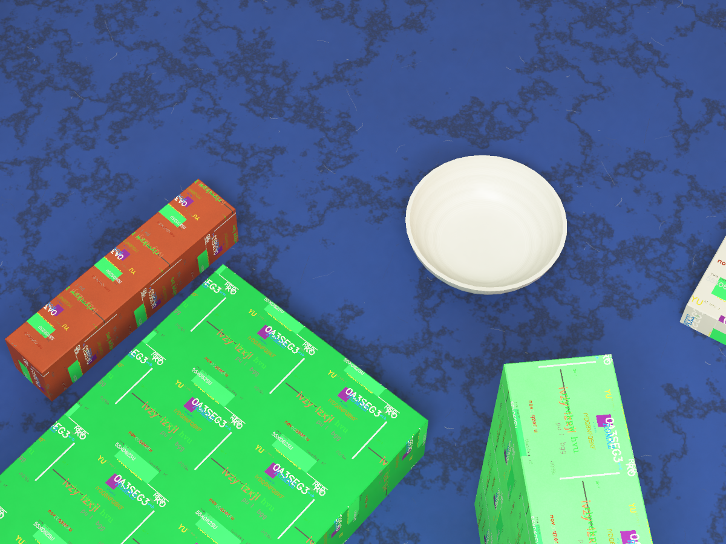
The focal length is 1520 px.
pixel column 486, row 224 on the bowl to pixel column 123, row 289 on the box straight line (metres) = 0.274
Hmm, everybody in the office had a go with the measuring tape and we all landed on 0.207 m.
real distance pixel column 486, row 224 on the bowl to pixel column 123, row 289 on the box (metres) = 0.207
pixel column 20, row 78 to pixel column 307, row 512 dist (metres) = 0.344
